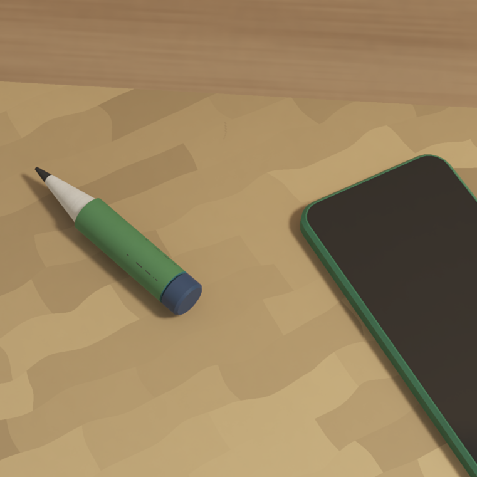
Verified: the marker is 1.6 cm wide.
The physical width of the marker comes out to 1.6 cm.
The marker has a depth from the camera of 58.6 cm.
